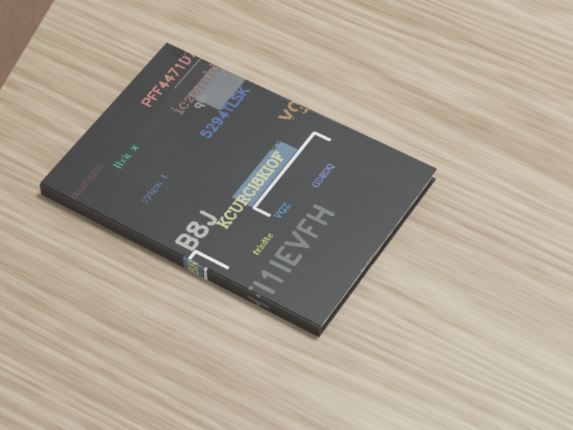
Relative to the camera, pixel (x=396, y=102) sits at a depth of 109 centimeters.
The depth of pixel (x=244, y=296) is 100.3 centimeters.
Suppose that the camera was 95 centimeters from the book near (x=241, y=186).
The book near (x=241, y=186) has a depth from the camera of 95 centimeters.
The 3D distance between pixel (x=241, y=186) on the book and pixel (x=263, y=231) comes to 3.1 centimeters.
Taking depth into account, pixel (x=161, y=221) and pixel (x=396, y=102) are 15 centimeters apart.
